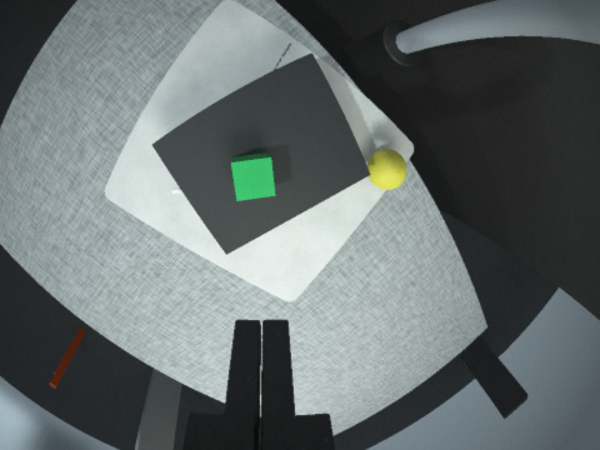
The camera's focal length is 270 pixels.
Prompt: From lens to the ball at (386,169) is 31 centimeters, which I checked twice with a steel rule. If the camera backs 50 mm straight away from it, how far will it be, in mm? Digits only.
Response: 360

